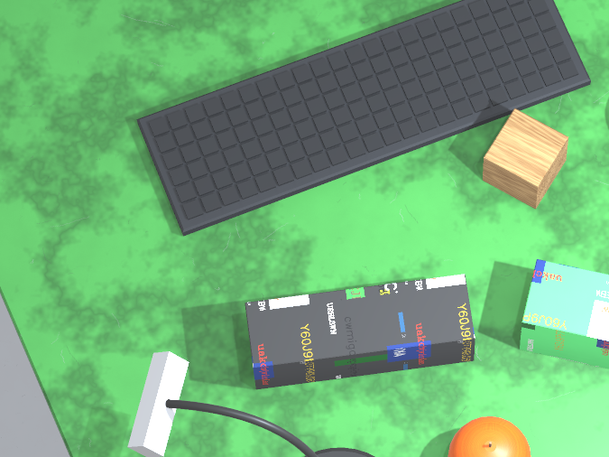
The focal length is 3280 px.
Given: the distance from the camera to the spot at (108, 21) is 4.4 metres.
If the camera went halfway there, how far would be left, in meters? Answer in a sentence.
It works out to 2.2 metres.
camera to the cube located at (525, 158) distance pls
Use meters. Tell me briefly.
4.2 metres.
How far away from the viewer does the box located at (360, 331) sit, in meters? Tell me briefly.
4.1 metres from the camera.
